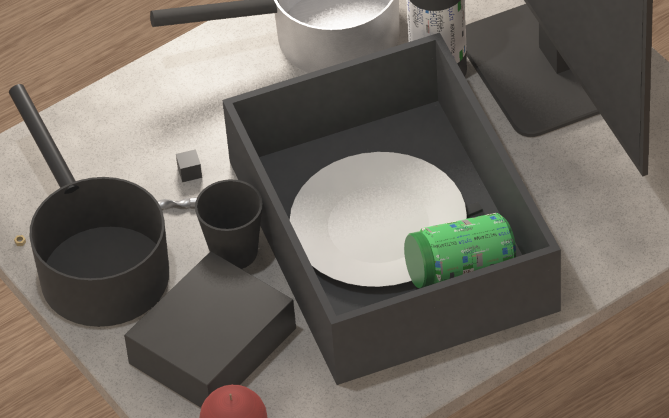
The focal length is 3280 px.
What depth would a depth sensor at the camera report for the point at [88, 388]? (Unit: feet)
About 16.1 ft from the camera.
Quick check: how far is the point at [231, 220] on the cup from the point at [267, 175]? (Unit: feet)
The distance is about 0.4 ft.
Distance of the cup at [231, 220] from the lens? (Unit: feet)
Roughly 13.8 ft.
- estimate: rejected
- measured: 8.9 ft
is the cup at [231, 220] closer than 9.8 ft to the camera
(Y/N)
Y
